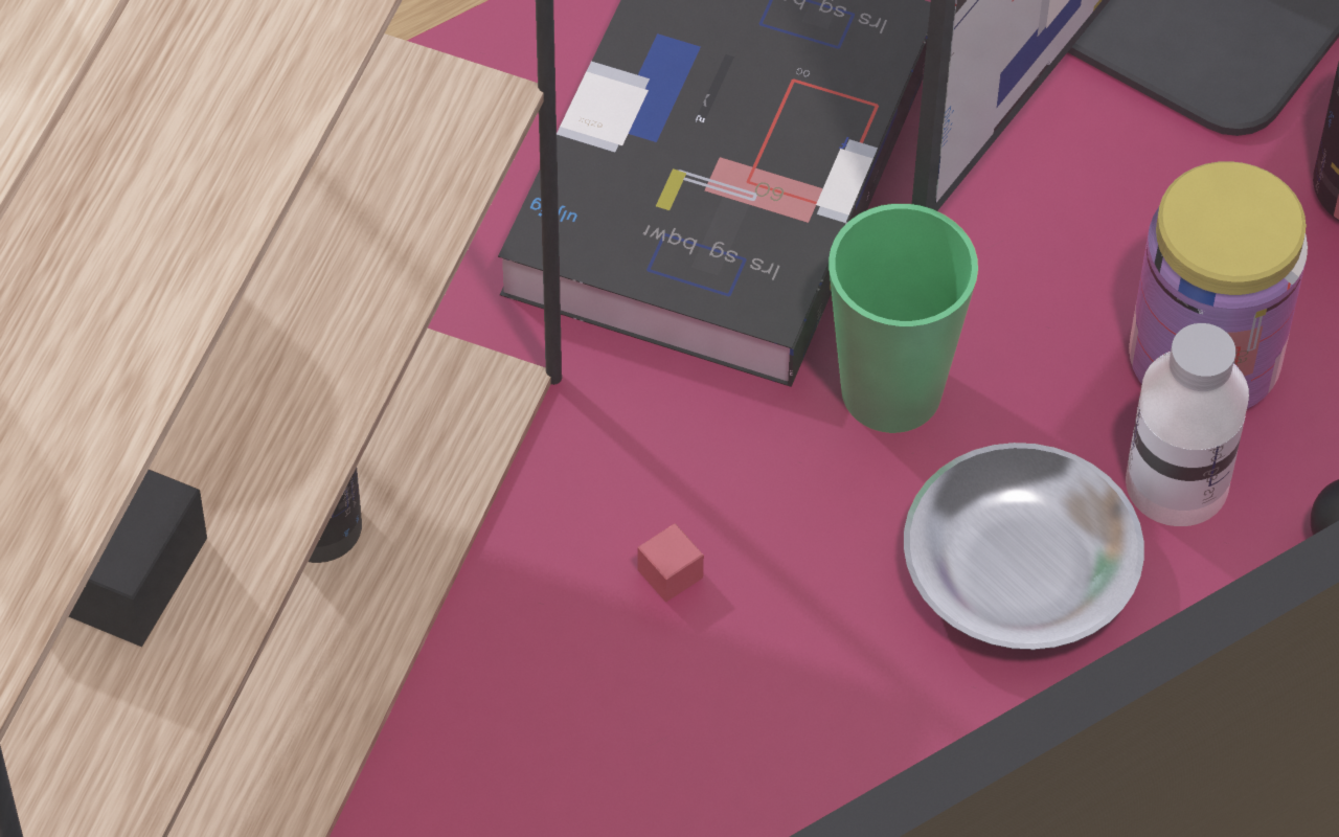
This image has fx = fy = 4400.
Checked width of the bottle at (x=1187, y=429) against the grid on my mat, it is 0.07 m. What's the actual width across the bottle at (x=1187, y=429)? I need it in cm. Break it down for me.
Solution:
Actual span ~ 7.0 cm (given)
No estimate is needed, so the answer is 7.0 cm.
